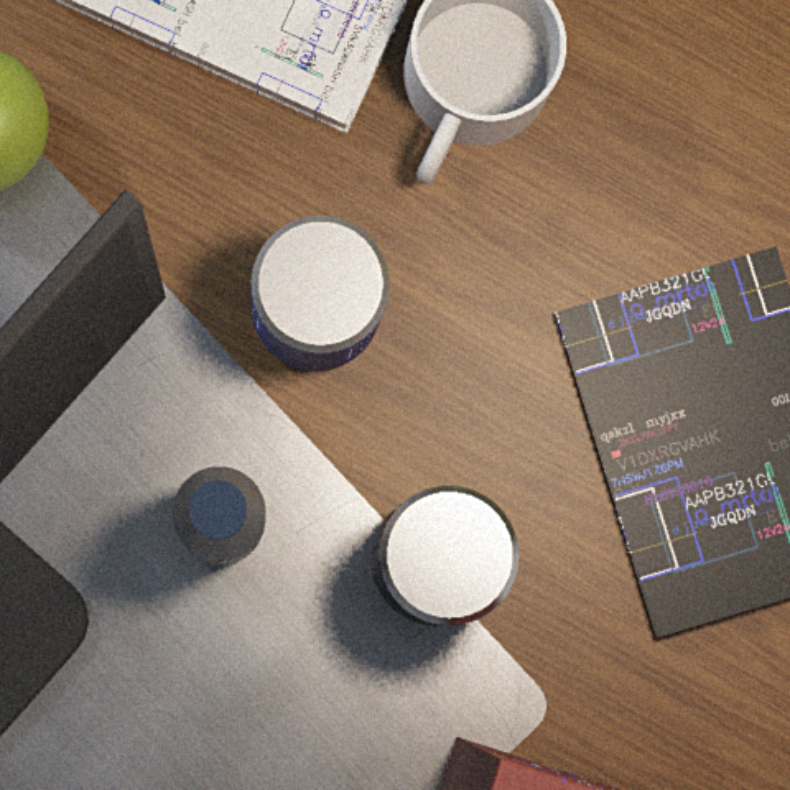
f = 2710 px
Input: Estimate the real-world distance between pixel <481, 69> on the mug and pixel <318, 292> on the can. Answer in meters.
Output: approximately 0.2 metres
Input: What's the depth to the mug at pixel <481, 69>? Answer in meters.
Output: approximately 1.56 metres
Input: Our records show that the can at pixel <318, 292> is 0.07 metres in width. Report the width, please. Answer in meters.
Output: 0.07 metres
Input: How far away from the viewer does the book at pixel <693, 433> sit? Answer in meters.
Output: approximately 1.49 metres
